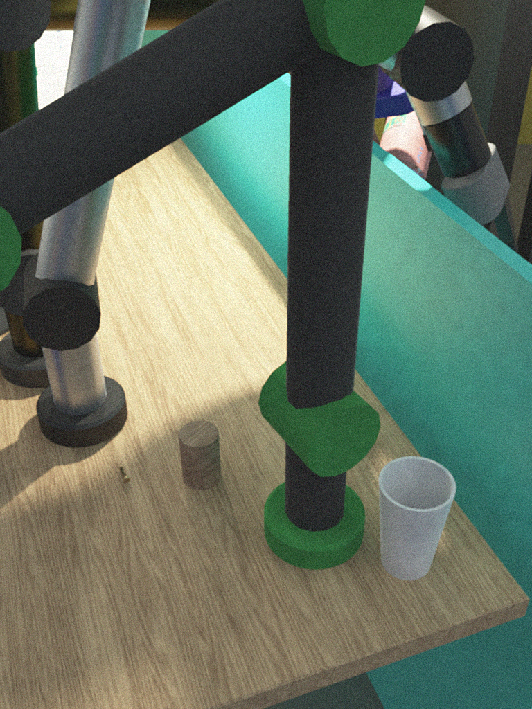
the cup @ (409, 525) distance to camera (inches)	28.3
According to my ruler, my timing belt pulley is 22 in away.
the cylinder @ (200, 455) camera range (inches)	33.2
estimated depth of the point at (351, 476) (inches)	35.1
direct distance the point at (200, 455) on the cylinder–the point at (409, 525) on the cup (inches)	9.5
